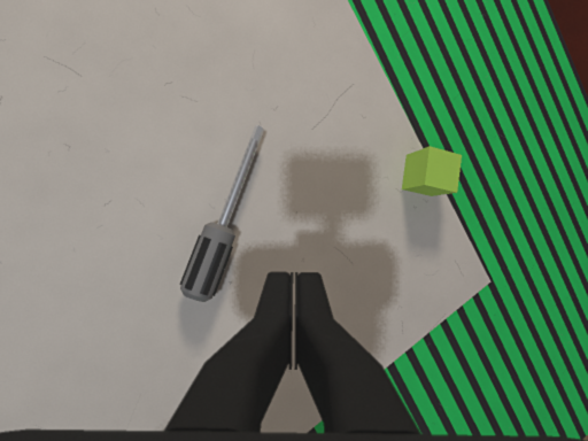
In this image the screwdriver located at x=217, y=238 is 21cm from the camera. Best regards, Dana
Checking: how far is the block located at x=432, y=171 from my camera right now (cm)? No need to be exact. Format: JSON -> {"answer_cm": 25}
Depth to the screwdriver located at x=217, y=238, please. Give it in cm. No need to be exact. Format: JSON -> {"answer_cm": 21}
